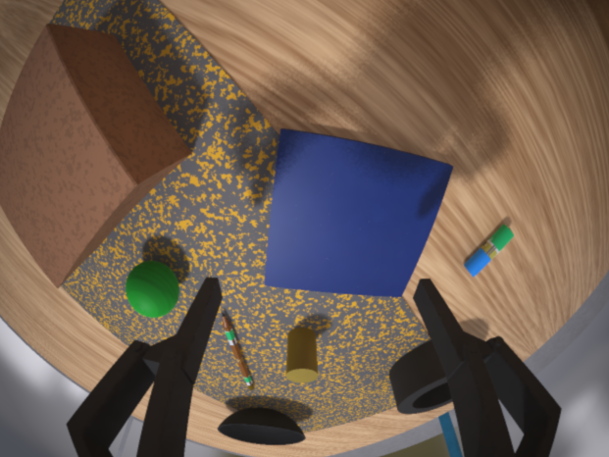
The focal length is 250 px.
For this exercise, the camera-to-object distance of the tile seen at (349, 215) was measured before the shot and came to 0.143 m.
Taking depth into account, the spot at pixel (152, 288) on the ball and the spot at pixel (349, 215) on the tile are 0.132 m apart.
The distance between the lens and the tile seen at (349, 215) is 0.143 m.
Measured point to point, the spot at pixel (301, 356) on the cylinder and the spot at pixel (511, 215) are 0.202 m apart.
